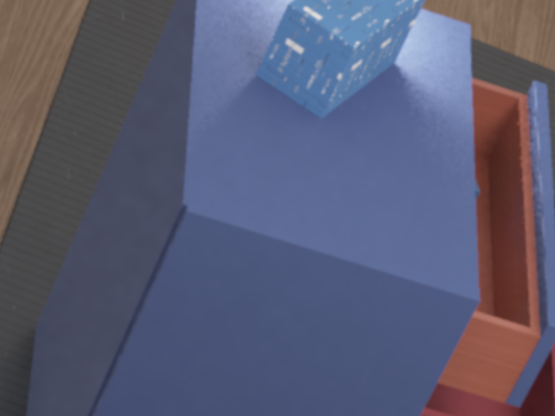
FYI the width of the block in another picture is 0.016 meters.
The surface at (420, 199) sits 2.98 meters from the camera.
